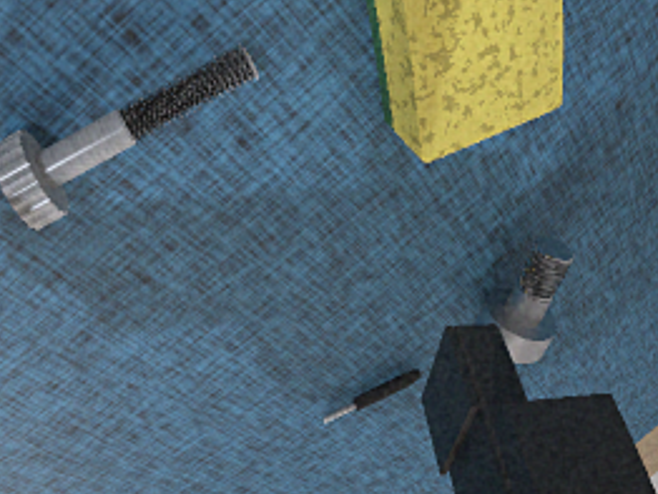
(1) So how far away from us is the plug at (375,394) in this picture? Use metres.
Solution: approx. 0.338 meters
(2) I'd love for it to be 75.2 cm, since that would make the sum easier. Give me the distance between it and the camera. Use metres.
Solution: approx. 0.338 meters
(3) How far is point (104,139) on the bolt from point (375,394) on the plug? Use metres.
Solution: approx. 0.206 meters
